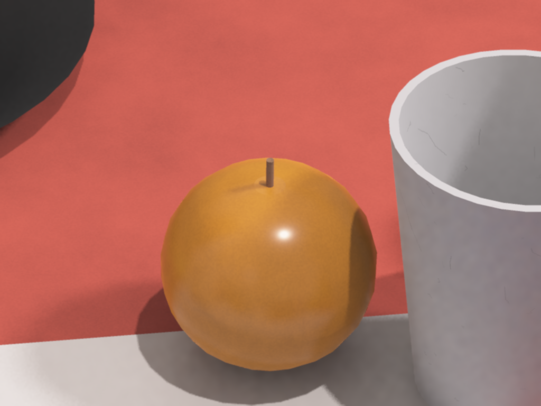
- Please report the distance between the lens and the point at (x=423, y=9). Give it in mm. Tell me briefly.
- Estimated at 954 mm.
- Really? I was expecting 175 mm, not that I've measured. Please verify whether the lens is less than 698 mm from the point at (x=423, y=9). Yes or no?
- no
